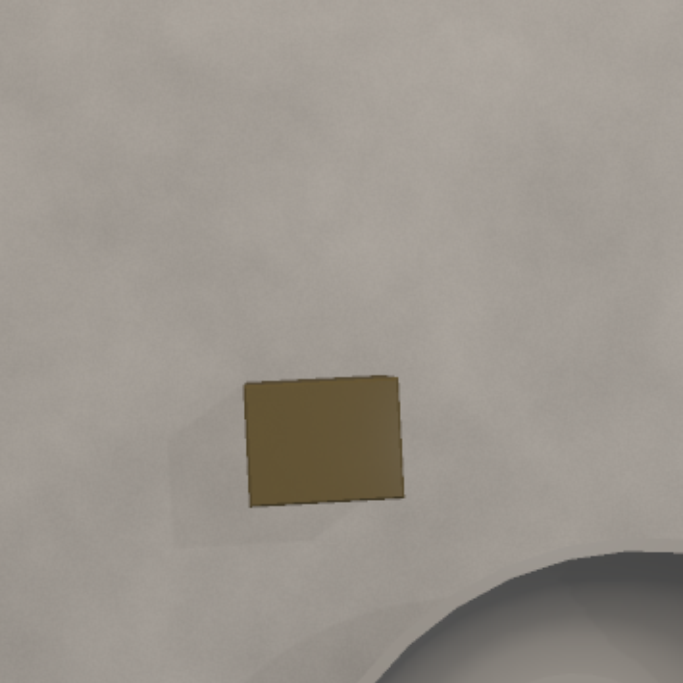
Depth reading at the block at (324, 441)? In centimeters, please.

18.9 cm

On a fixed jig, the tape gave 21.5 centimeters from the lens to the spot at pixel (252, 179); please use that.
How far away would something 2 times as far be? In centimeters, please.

43 cm

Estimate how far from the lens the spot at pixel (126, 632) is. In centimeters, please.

20.9 cm

